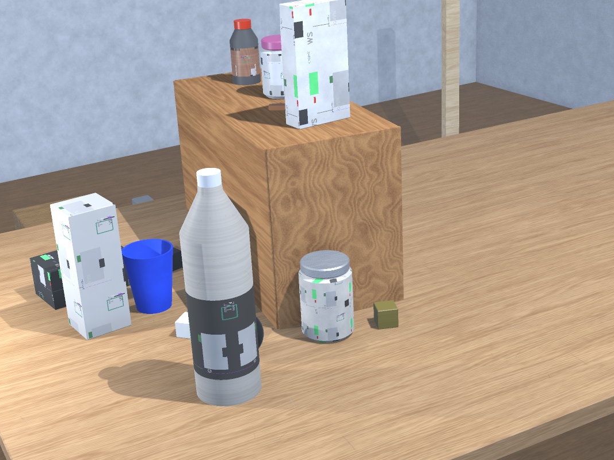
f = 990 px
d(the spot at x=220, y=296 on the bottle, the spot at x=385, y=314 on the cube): 32 cm.
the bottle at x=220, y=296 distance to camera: 124 cm.
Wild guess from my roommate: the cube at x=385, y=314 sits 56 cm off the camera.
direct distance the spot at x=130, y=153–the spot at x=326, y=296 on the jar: 391 cm.
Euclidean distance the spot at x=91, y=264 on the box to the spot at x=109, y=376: 18 cm.
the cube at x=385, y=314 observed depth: 147 cm.
